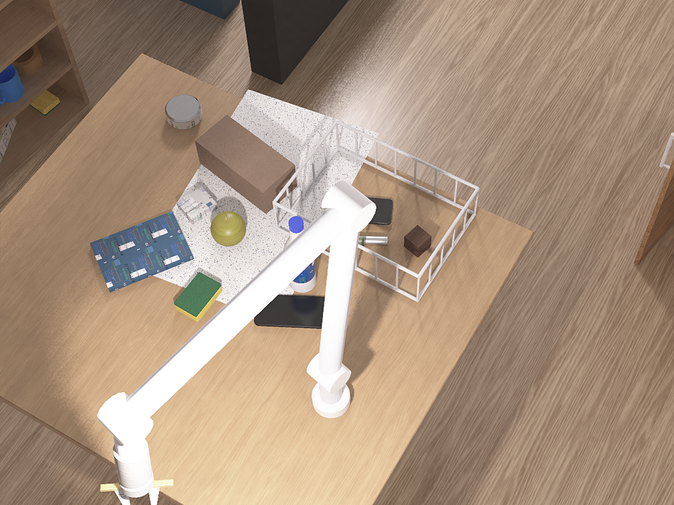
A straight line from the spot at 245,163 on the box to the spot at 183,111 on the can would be 0.25 m long.
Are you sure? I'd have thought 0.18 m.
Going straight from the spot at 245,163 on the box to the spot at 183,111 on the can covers 0.25 m.
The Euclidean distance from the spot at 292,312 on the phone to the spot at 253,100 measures 0.6 m.
